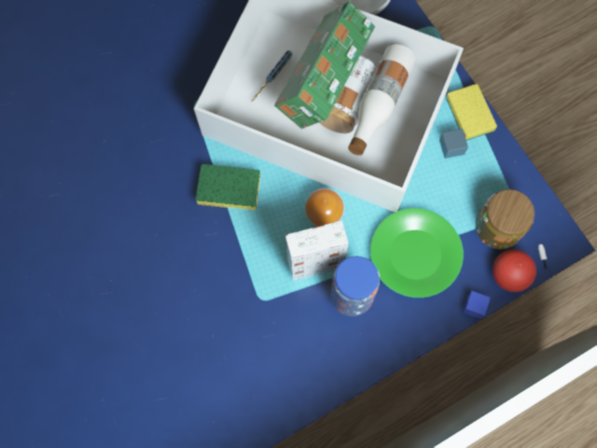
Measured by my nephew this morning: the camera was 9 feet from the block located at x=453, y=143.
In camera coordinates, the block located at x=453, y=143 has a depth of 9 feet.
